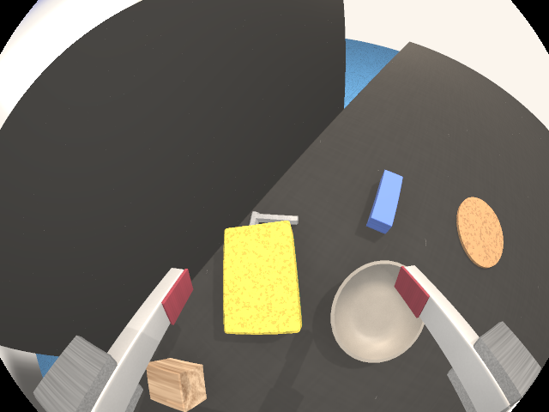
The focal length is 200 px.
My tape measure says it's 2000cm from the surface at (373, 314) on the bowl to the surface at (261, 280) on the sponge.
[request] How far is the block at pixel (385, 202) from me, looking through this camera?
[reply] approximately 17.3cm
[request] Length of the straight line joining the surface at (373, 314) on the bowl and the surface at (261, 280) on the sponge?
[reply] That 2000cm doesn't fit this picture. I'd estimate 10.7cm.
